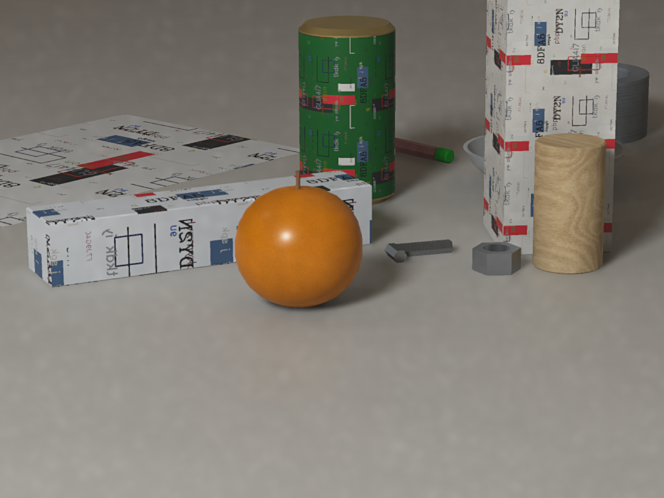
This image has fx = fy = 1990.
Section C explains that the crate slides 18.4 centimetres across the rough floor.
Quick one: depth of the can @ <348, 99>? 133.3 centimetres
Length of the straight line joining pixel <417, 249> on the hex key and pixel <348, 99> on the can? 14.6 centimetres
